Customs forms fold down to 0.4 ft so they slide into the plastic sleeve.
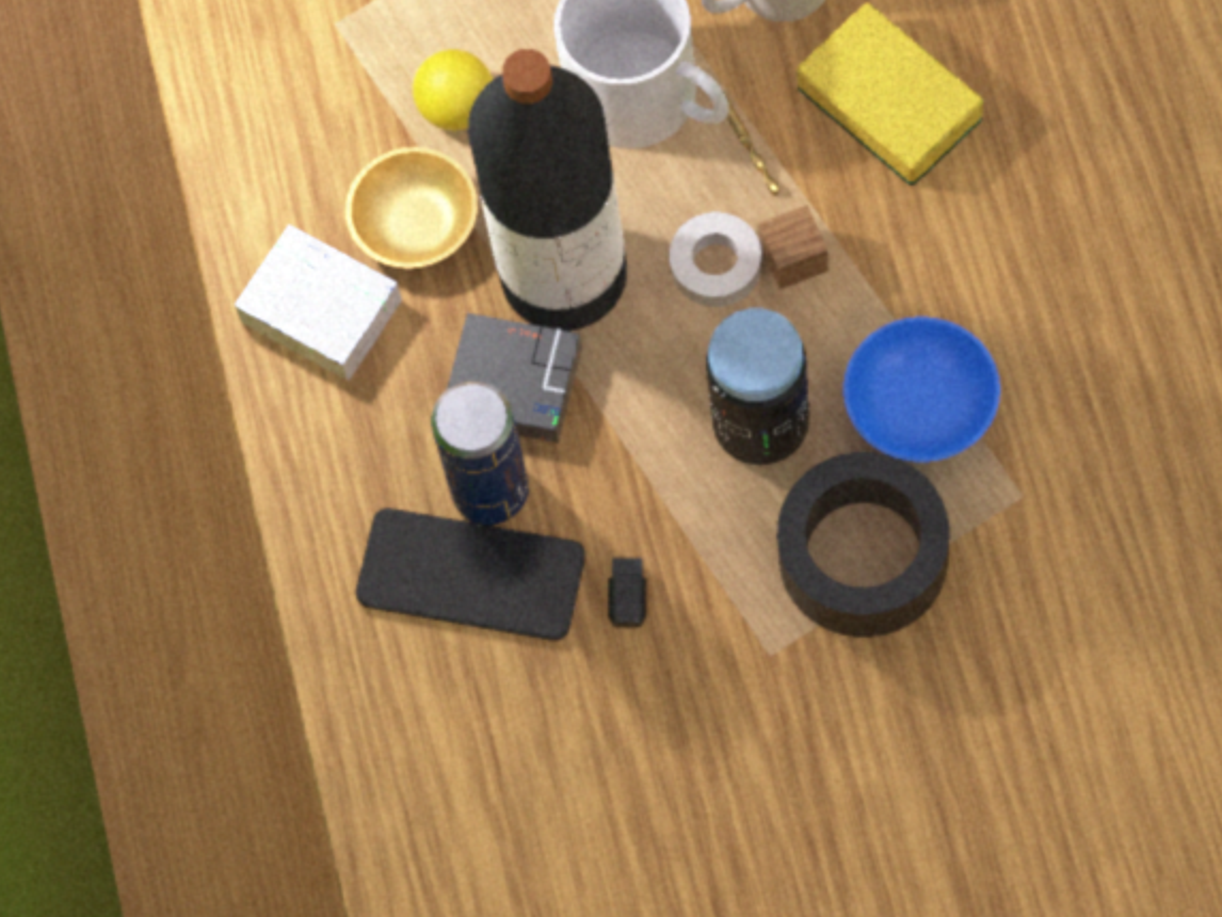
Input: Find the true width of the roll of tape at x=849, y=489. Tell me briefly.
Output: Something like 0.4 ft.
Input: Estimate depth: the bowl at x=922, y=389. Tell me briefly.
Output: Maybe 8.9 ft.
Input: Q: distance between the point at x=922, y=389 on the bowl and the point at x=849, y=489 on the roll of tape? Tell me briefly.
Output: My estimate is 0.3 ft.
